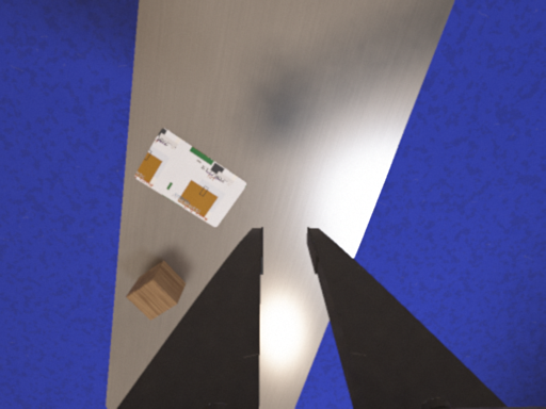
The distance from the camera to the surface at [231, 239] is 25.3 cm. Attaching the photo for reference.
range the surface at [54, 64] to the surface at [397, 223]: 26.6 cm
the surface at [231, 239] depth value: 25.3 cm
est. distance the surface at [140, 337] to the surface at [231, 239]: 13.4 cm
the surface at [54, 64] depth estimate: 20.7 cm
